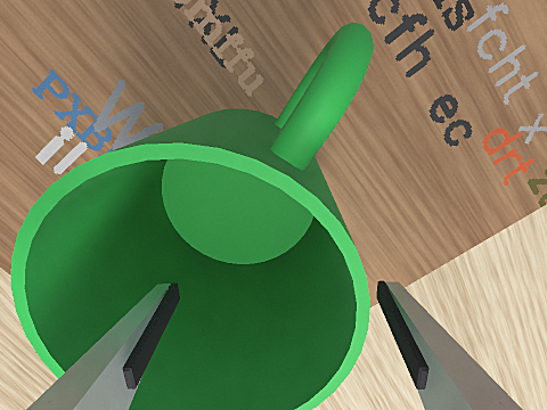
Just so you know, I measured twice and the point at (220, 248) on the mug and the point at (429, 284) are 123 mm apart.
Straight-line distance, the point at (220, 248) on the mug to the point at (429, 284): 123 mm.
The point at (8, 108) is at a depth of 157 mm.
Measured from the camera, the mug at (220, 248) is 176 mm away.
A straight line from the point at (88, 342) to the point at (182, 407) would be 35 mm long.
